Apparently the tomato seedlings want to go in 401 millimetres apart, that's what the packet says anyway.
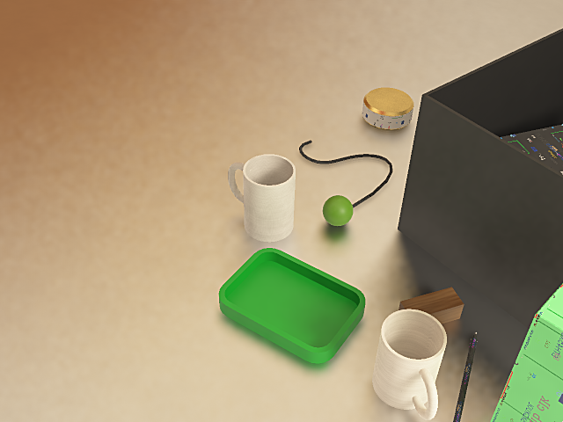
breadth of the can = 81 millimetres.
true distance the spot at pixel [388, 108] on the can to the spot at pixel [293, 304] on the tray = 426 millimetres.
